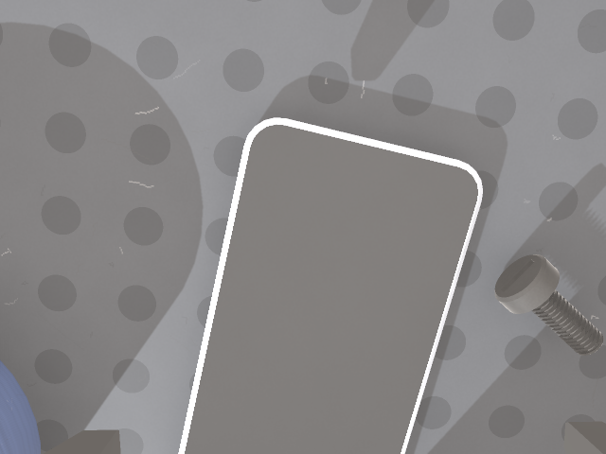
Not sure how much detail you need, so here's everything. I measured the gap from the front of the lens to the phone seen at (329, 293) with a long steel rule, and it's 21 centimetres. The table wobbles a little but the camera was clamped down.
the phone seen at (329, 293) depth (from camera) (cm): 21
